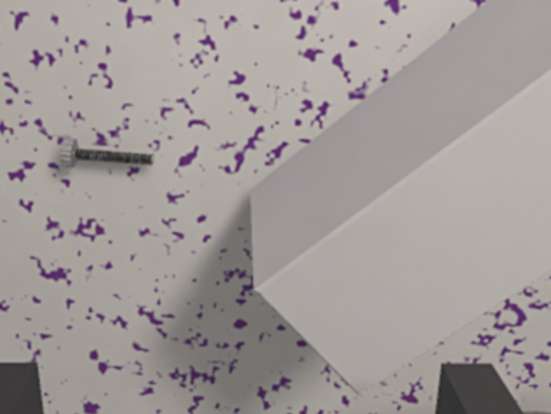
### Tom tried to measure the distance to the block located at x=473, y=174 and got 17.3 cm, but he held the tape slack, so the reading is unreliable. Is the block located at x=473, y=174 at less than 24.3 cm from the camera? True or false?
true

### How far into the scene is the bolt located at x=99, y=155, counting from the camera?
23.5 cm

